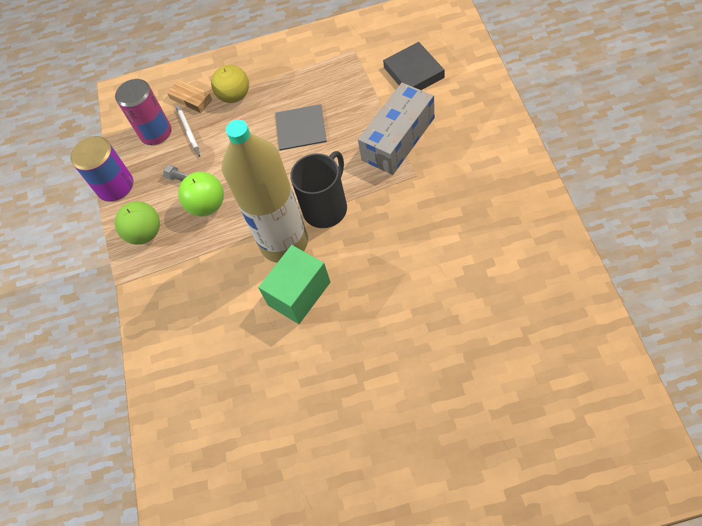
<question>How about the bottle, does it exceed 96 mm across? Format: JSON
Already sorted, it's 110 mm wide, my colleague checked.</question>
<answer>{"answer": true}</answer>
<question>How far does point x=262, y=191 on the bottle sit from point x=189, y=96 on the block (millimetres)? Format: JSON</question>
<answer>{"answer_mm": 625}</answer>
